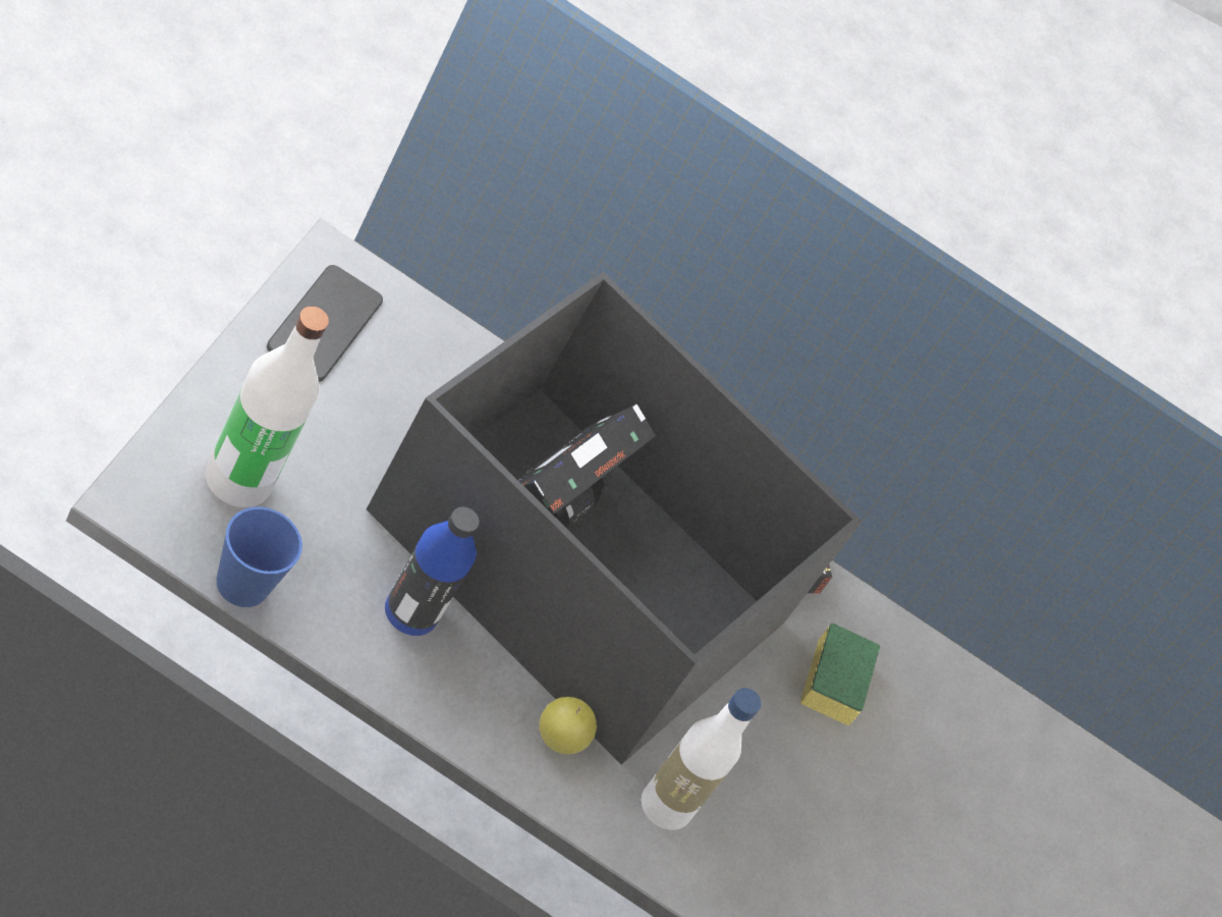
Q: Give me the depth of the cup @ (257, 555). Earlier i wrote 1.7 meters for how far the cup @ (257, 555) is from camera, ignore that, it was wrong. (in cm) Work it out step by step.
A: Physical size ≈ 10.6 cm
Endpoints: (220, 592), (285, 516)
Apparent size = √((285 - 220)² + (592 - 516)²) = 100 px
Focal length ≈ 3170 px
Depth = focal length × physical size / apparent size = 3170 × 10.6 / 100 = 336.0 cm
